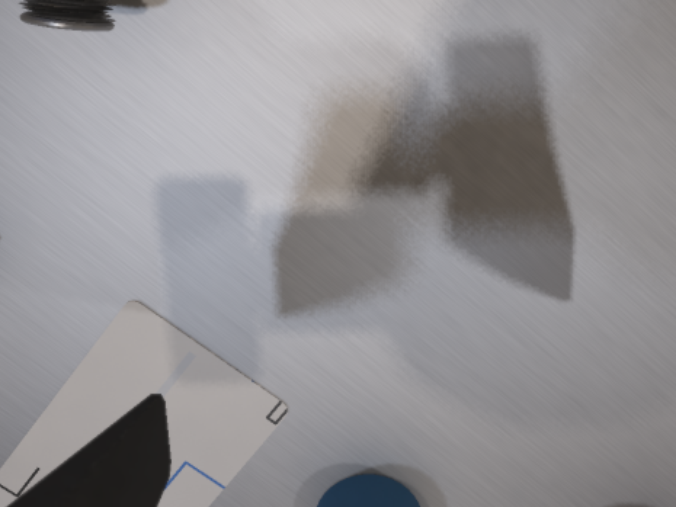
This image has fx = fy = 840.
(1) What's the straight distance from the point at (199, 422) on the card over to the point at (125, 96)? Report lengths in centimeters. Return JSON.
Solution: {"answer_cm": 9.2}
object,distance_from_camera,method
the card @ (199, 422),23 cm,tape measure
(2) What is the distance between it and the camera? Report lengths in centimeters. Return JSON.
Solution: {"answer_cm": 23}
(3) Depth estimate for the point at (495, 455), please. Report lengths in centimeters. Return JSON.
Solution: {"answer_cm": 22.9}
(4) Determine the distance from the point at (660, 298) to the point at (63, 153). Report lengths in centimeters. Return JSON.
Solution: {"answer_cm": 15.4}
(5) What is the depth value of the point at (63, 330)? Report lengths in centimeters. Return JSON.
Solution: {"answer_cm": 22.5}
